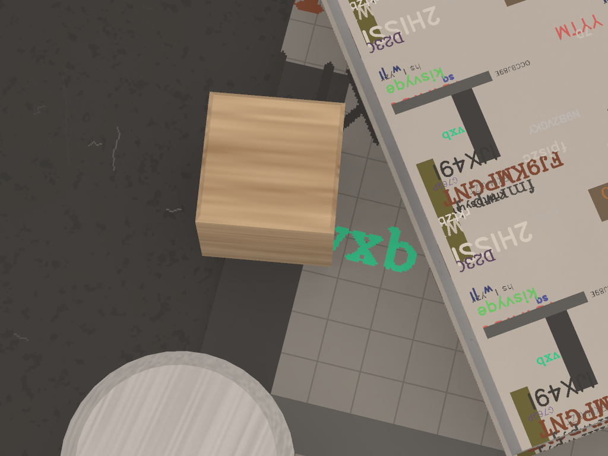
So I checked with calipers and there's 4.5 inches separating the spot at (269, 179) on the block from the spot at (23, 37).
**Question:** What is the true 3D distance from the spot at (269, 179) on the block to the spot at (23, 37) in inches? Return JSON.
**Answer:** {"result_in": 4.5}

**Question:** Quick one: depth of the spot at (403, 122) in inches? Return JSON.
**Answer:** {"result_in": 19.9}

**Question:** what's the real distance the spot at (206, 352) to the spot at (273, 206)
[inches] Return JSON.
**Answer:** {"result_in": 2.3}

